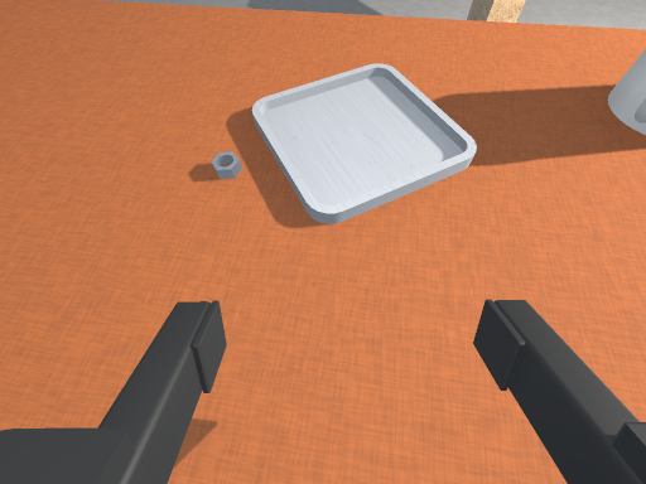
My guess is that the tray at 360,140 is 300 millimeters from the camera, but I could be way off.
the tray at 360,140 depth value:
224 millimeters
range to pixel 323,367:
148 millimeters
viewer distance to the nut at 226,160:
215 millimeters
